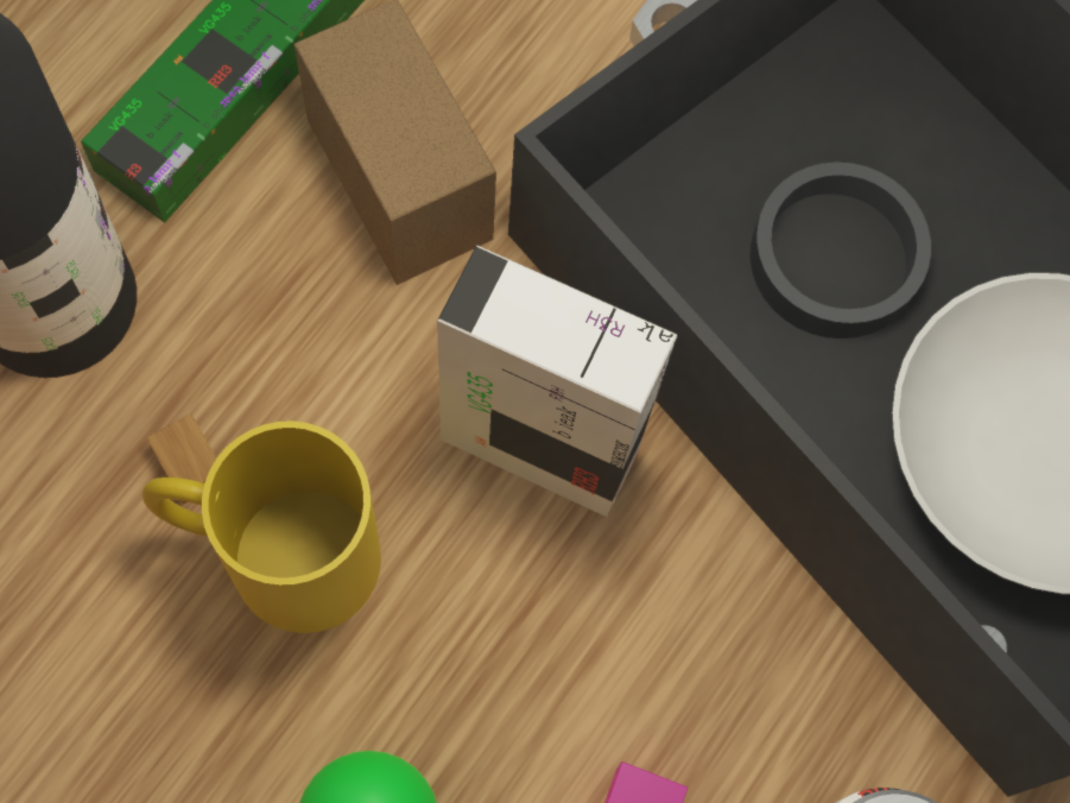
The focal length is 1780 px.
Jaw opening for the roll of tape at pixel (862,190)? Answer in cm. 9 centimeters.
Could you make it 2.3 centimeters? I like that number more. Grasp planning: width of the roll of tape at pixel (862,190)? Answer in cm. 9 centimeters.
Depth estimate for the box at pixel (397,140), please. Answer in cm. 87.9 centimeters.
